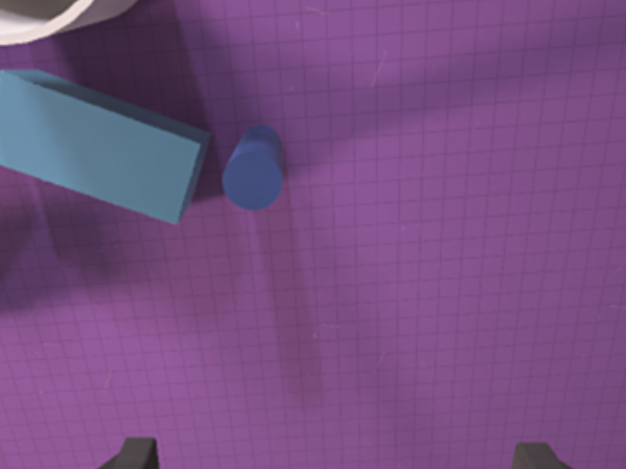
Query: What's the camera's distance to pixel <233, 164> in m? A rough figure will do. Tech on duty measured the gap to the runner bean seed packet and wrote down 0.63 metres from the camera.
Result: 0.17 metres
